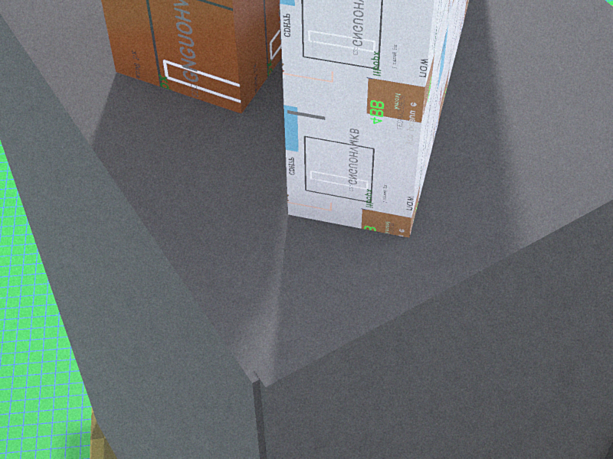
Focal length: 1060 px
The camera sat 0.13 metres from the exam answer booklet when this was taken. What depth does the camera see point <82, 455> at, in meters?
1.888 m
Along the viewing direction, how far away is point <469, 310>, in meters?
0.479 m
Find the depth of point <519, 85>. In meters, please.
0.531 m
